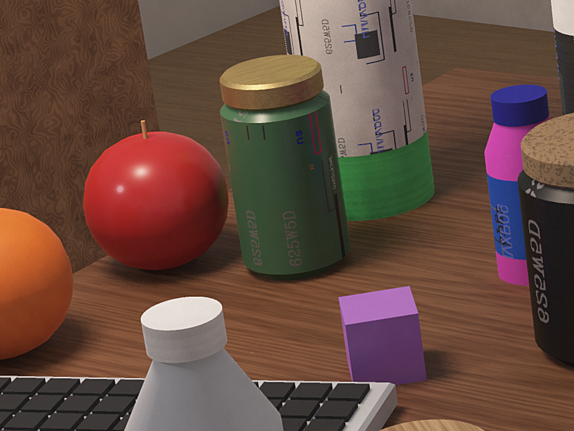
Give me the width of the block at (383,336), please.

0.037 m.

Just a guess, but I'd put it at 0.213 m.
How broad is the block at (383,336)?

0.037 m.

